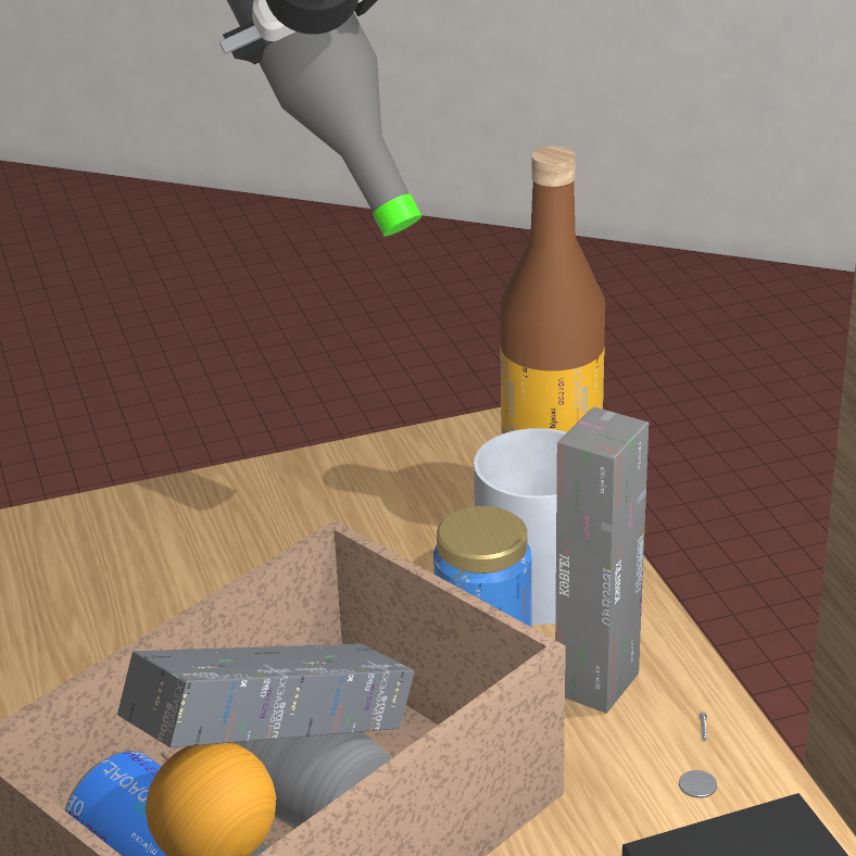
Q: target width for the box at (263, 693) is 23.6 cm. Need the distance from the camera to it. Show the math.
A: Actual size ≈ 5.6 cm
Edges: (264, 646), (267, 739)
Size in the image = √((267 − 264)² + (739 − 646)²) = 93 px
Focal length ≈ 1860 px
Depth = focal length × actual size ÷ size in the image = 1860 × 5.6 ÷ 93 = 112.0 cm
